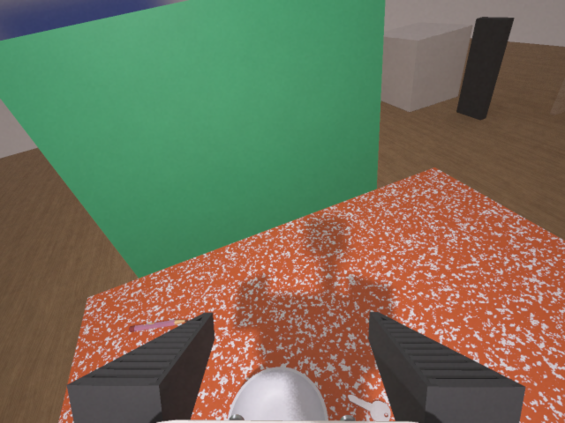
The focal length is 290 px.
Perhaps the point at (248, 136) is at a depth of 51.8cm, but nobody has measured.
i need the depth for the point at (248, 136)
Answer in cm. about 64.6cm
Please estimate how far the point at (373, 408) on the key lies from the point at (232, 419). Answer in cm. about 27.1cm
